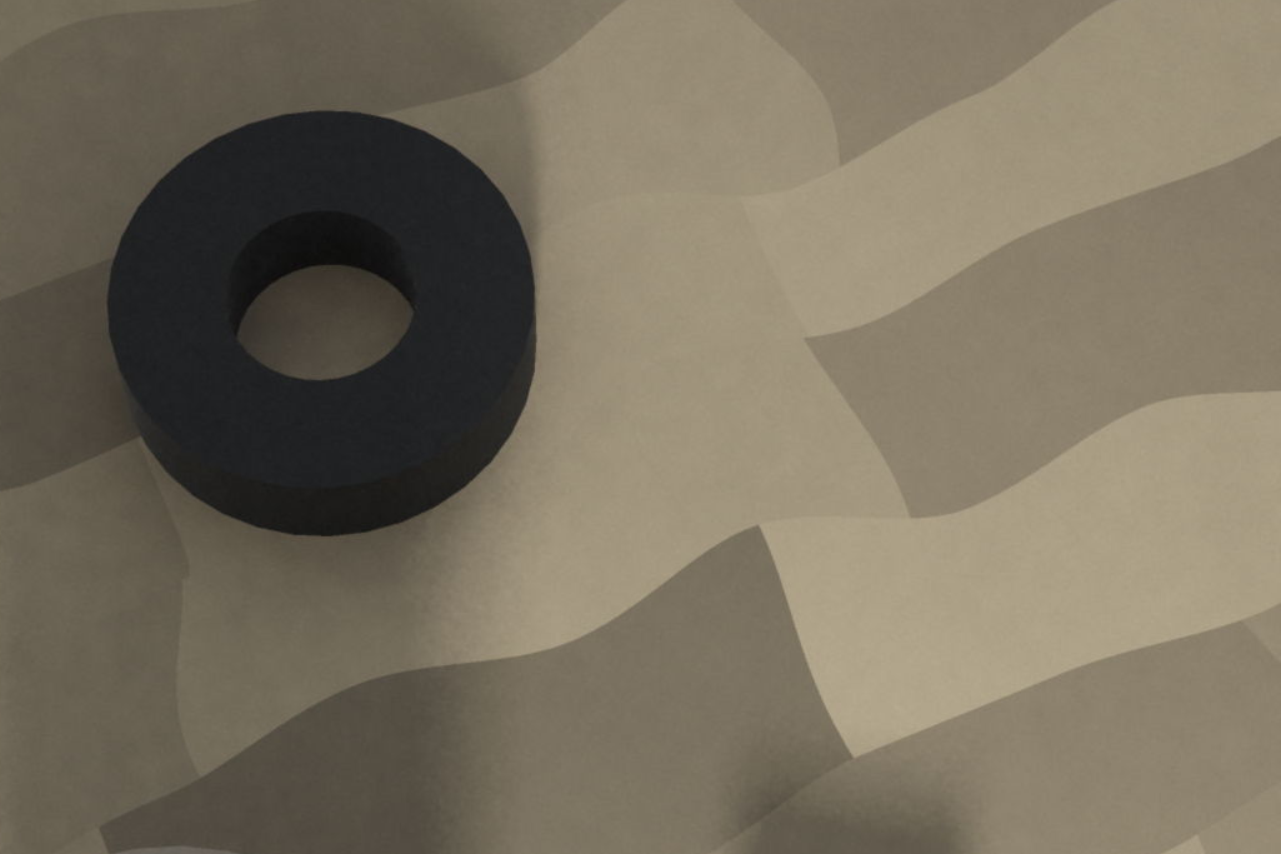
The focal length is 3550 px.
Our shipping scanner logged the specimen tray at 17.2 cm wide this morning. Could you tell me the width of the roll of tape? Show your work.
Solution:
Depth ≈ 58.9 cm
Opposite edges: (122, 377), (531, 268)
Apparent size = √((531 - 122)² + (377 - 268)²) = 423 px
Physical size = depth × apparent size / focal length = 58.9 × 423 / 3550 = 7.0 cm
